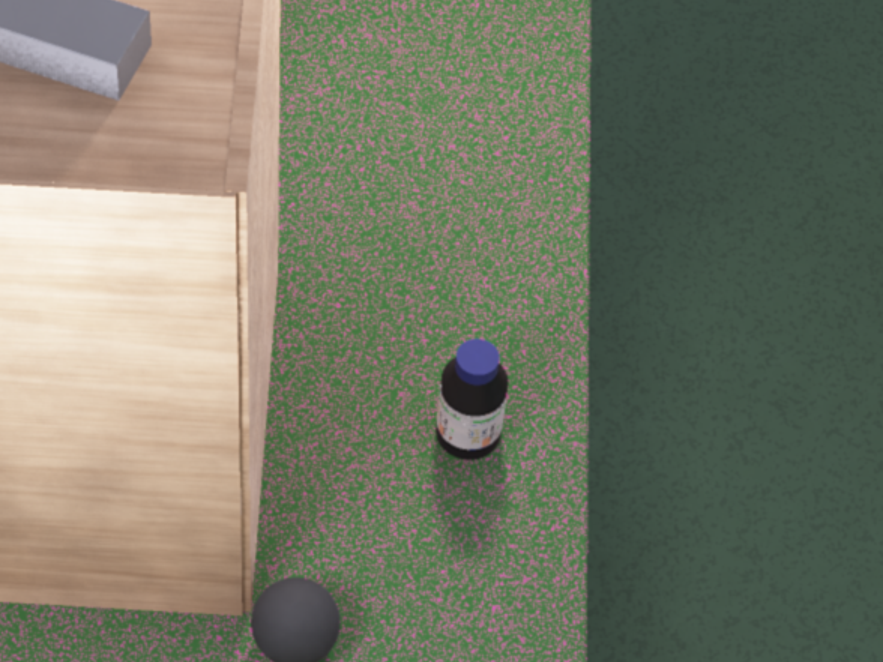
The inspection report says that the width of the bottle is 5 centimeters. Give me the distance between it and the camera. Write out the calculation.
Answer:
True size ~ 5.0 cm (from the question)
Opposite edges: (439, 395), (504, 403)
Size in pixels = sqrt((504 - 439)**2 + (403 - 395)**2) = 65 px
Focal length ~ 2420 px
Distance from the camera = focal length * true size / size in pixels = 2420 * 5.0 / 65 = 186.2 cm
